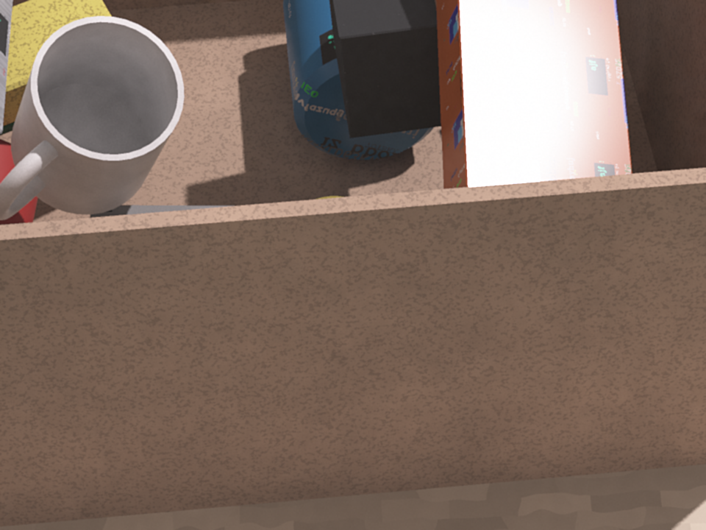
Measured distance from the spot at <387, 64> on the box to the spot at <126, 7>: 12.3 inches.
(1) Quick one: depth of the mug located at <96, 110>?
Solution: 38.4 inches
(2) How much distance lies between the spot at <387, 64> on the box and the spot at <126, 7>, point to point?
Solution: 12.3 inches
